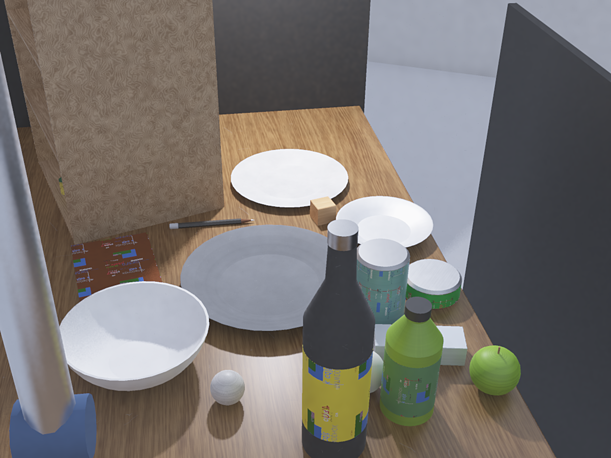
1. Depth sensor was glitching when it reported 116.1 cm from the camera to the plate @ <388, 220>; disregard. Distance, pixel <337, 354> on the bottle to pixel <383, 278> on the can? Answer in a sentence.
A string stretched from pixel <337, 354> on the bottle to pixel <383, 278> on the can would measure 25.3 cm.
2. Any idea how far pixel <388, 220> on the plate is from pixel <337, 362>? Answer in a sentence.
A straight line from pixel <388, 220> on the plate to pixel <337, 362> would be 54.6 cm long.
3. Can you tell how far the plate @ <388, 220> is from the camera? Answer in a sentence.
Along the camera's viewing axis, the plate @ <388, 220> is 128.6 cm out.
